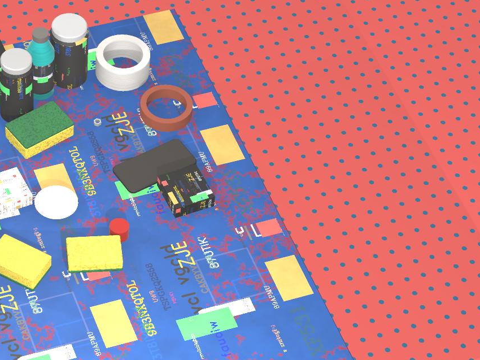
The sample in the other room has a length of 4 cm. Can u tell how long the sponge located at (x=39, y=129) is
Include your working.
Depth ~ 335.7 cm
Opposite edges: (11, 143), (67, 115)
Size in the image = sqrt((67 - 11)**2 + (143 - 115)**2) = 63 px
Focal length ~ 1830 px
Actual size = depth * size in the image / focal length = 335.7 * 63 / 1830 = 11.6 cm
